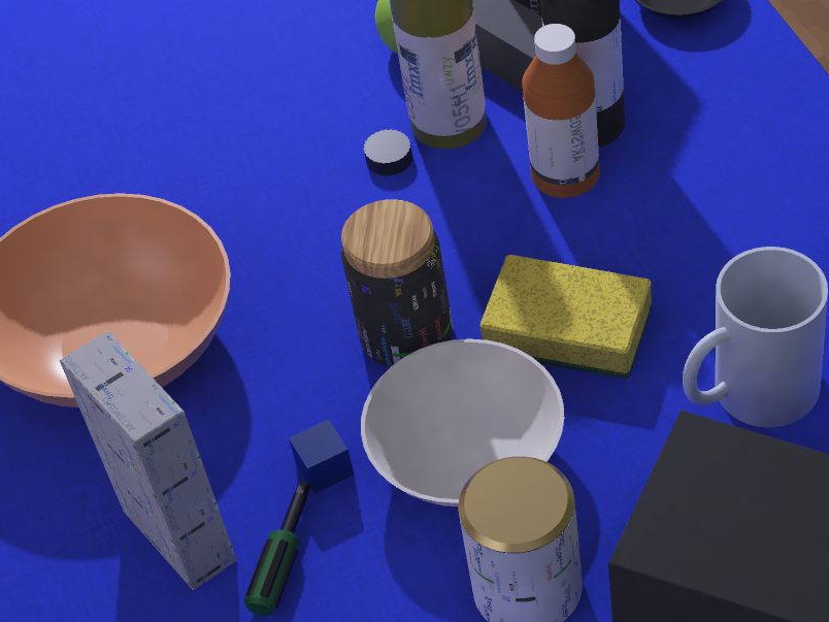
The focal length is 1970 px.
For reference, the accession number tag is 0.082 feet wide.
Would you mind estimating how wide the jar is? 0.2 feet
